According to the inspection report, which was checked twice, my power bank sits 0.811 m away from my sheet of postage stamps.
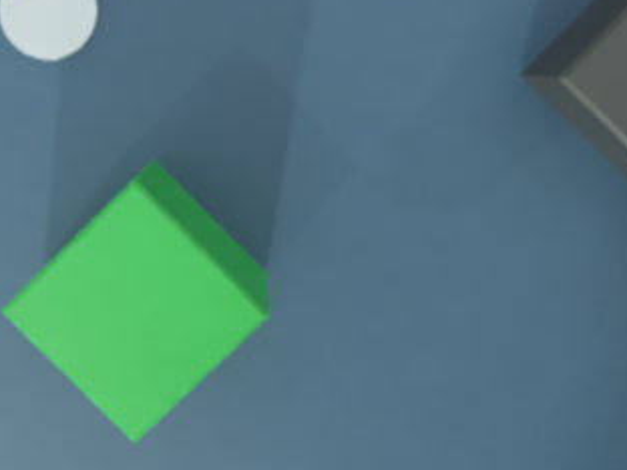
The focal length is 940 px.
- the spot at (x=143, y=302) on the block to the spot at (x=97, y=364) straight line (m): 0.016
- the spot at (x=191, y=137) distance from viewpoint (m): 0.215
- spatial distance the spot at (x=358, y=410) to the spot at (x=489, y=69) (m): 0.086
